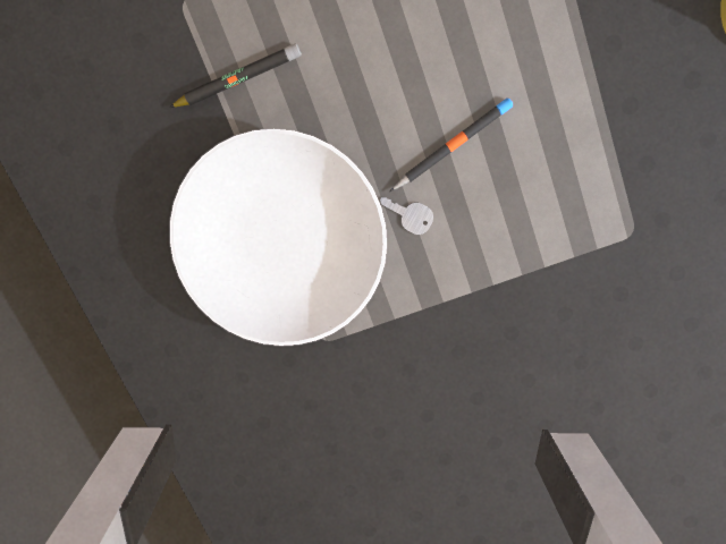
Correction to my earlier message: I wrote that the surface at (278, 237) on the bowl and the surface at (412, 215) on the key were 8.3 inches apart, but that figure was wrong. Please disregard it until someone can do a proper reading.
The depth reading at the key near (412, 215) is 15.9 inches.
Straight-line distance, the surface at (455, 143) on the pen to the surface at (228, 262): 8.7 inches.
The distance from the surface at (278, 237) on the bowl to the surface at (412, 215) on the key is 4.7 inches.
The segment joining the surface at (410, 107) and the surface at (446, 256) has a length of 5.2 inches.
